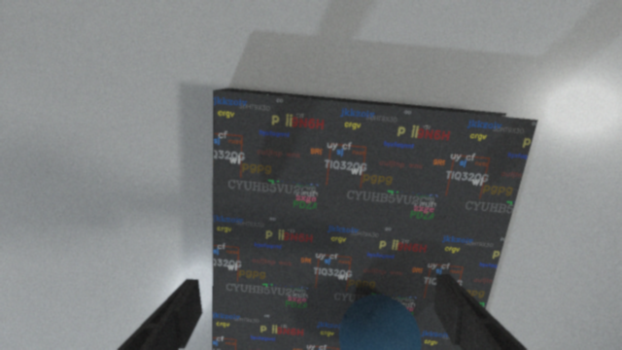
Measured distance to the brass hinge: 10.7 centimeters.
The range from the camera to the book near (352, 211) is 18.4 centimeters.
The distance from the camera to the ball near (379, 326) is 16.5 centimeters.
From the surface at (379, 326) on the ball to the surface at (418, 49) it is 14.7 centimeters.
